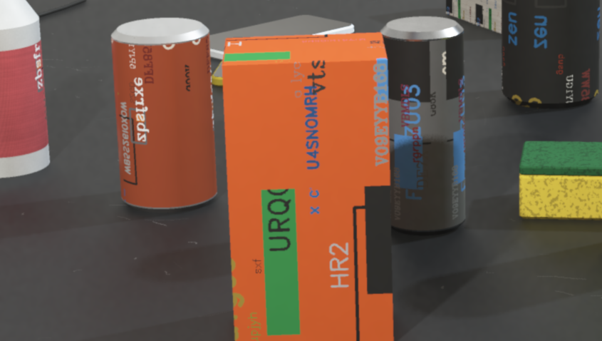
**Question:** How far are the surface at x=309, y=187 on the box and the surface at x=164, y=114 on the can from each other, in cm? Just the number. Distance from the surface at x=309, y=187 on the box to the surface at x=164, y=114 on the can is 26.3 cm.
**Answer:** 26.3

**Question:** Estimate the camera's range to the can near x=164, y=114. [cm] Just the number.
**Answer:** 126.3

